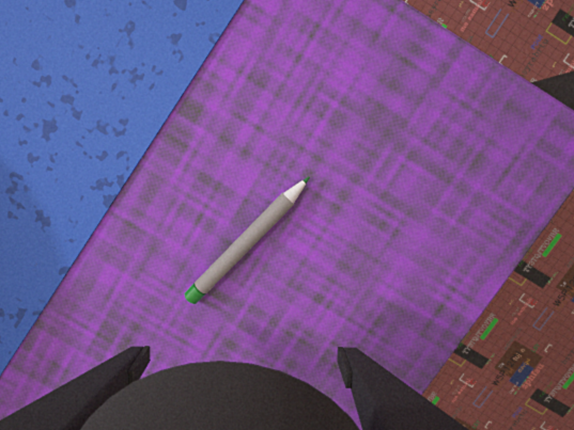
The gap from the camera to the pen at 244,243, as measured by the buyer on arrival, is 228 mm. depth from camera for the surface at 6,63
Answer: 218 mm
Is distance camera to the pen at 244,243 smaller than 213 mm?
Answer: No
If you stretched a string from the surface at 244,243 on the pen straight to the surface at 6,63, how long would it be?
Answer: 175 mm
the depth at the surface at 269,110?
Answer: 225 mm
